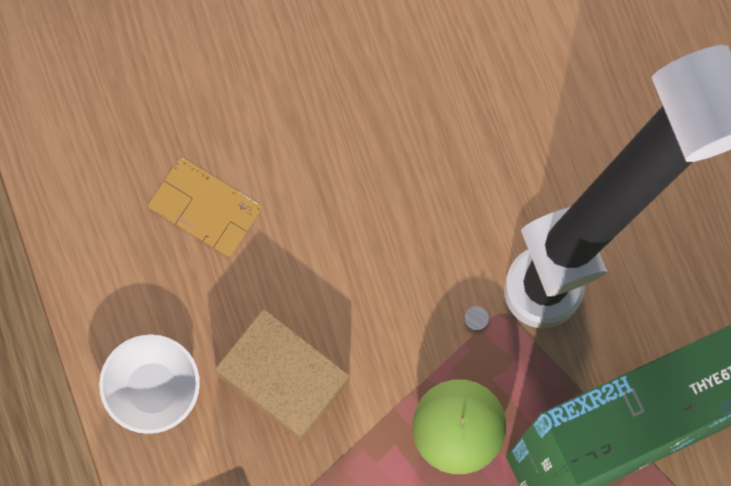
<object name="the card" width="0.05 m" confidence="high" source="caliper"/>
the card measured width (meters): 0.05
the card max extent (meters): 0.08
